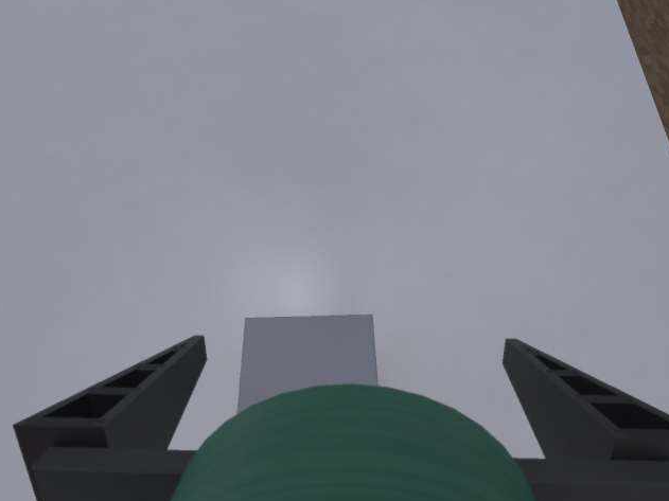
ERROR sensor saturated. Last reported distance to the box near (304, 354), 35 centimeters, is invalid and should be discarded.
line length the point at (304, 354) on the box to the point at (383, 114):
23.4 centimeters.
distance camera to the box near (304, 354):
18 centimeters.
